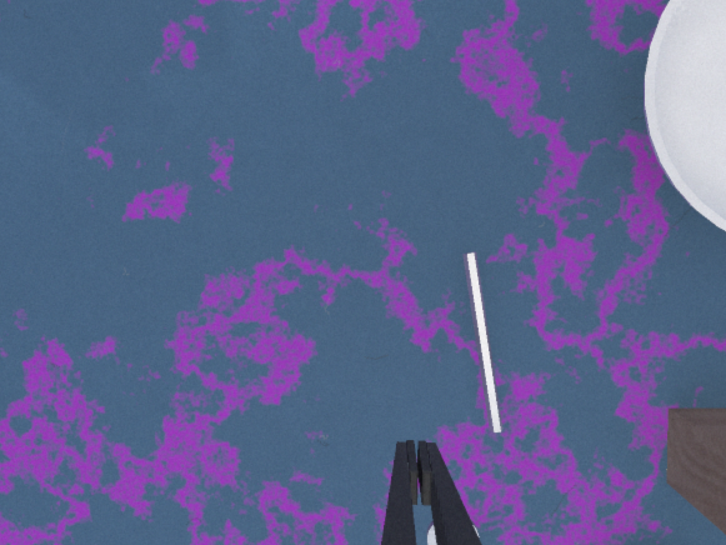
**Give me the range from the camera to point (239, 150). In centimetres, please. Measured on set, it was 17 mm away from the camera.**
About 17.1 centimeters, going by the photo. Is 17 mm a typo?

